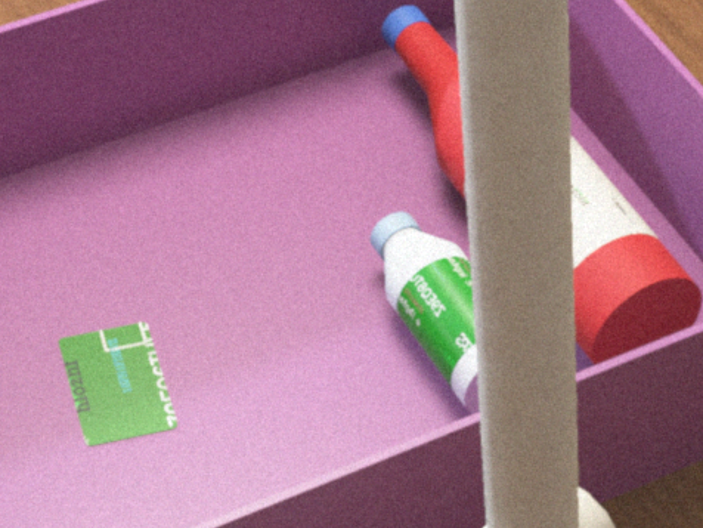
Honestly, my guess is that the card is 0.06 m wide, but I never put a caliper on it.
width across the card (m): 0.05
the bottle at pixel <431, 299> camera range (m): 1.39
